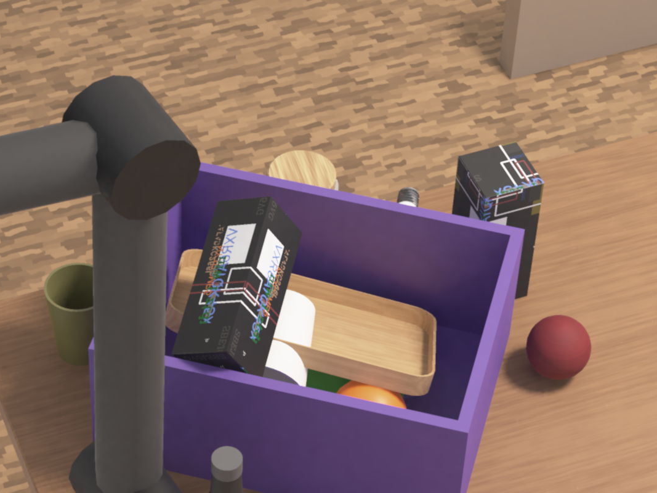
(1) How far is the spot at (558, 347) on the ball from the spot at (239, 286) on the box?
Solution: Around 0.39 m, point to point.
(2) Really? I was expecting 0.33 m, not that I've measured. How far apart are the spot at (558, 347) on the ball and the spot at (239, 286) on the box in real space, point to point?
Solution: roughly 0.39 m
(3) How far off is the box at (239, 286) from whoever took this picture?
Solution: I'd say 2.4 m.
